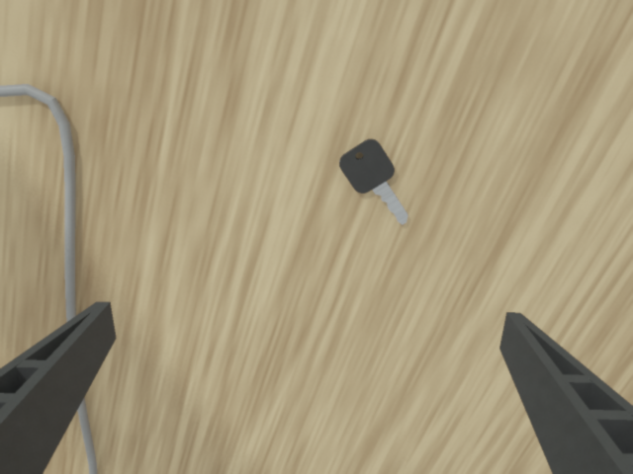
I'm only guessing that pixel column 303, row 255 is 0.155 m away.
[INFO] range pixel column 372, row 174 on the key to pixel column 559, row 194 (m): 0.094
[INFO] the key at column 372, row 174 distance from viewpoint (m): 0.256
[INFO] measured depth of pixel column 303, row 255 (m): 0.28
